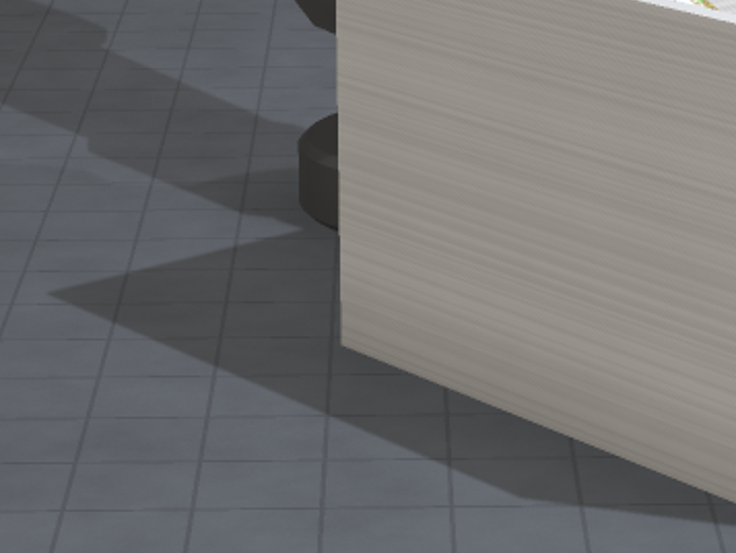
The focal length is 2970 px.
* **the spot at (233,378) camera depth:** 115.9 centimeters
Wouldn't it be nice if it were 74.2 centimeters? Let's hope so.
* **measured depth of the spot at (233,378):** 115.9 centimeters
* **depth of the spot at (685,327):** 103.3 centimeters
